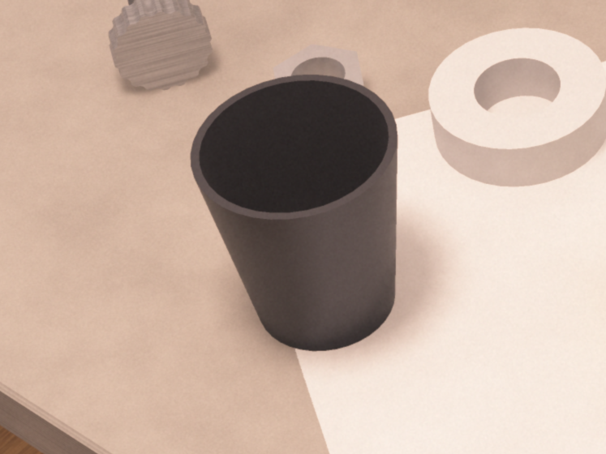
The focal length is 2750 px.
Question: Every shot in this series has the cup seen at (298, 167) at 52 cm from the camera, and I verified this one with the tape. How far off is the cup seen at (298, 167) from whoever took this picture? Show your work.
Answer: Distance = 52.0 cm (from the question)
So the depth is 52.0 cm.
